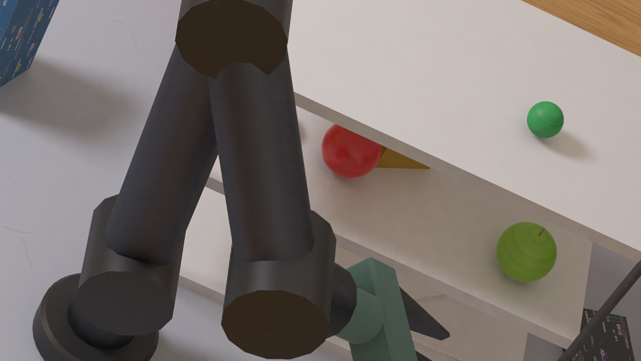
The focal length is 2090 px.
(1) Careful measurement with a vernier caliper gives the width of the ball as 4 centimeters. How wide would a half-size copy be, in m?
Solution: 0.02
